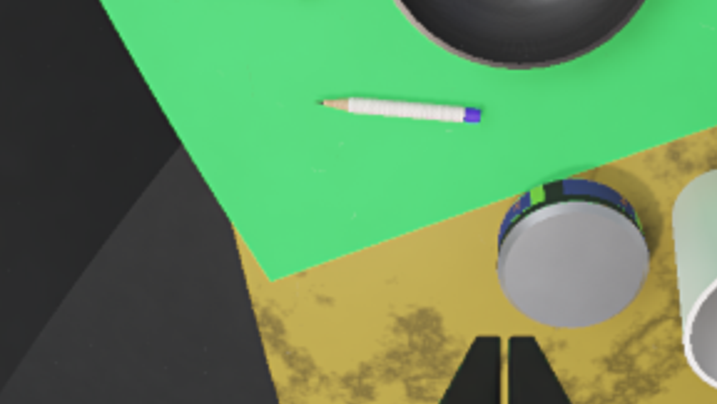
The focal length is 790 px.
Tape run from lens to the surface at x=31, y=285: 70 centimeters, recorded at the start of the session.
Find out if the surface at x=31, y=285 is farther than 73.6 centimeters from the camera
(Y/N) N.
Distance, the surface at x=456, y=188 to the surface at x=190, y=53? 14.9 centimeters.
